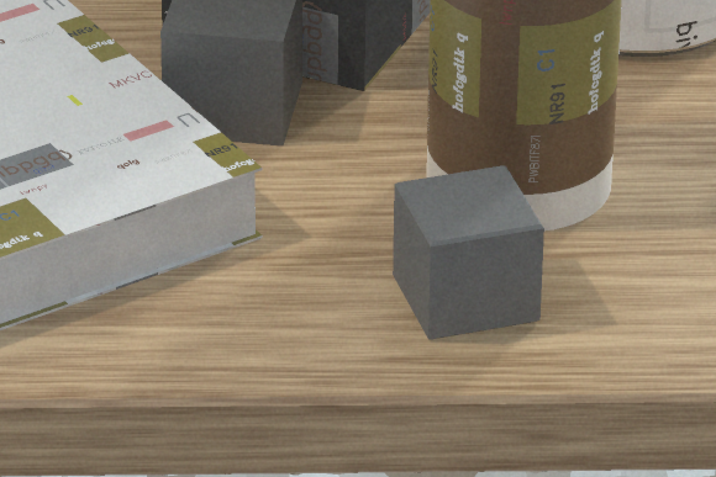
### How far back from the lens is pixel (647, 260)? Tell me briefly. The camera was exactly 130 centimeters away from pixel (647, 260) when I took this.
130 centimeters from the camera.

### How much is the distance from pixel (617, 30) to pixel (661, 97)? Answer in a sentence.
I get 10 centimeters.

